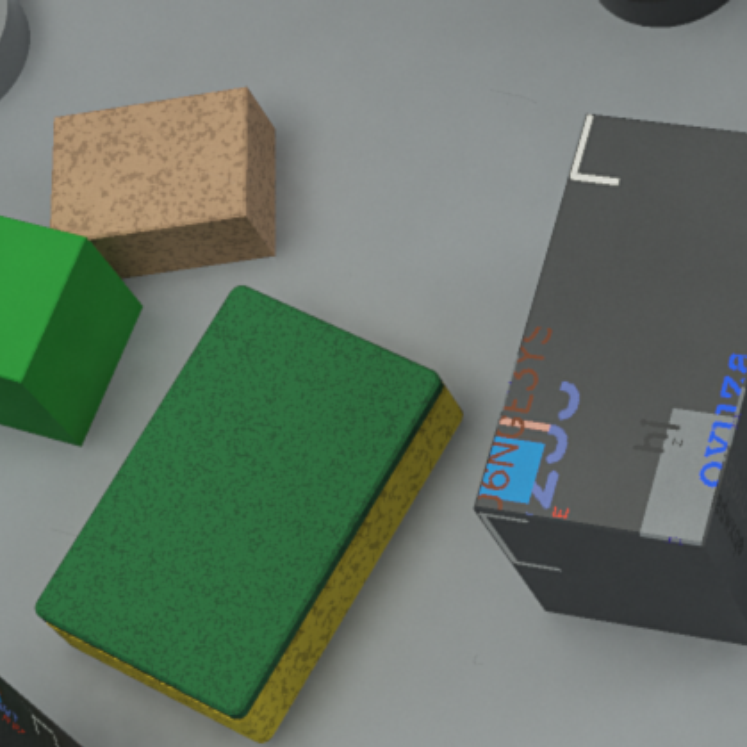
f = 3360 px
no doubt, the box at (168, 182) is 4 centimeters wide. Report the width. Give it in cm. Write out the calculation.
Physical span ≈ 4.0 cm (your figure)
So the width is 4.0 cm.
